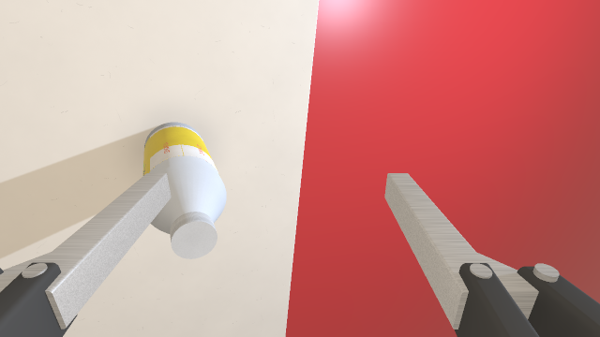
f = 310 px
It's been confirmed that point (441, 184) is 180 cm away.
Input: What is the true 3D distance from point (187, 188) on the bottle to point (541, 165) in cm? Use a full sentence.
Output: The Euclidean distance from point (187, 188) on the bottle to point (541, 165) measures 260.5 centimetres.
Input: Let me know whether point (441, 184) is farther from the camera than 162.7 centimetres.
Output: Yes.
